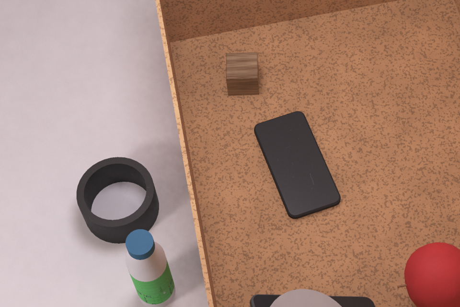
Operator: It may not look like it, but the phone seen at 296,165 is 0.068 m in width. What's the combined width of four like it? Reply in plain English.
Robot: Going by the figure you gave, it's 0.272 m.
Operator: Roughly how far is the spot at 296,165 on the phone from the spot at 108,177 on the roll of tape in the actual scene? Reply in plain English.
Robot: The spot at 296,165 on the phone and the spot at 108,177 on the roll of tape are 0.235 m apart.
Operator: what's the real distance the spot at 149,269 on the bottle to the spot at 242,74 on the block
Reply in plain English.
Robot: A string stretched from the spot at 149,269 on the bottle to the spot at 242,74 on the block would measure 0.317 m.
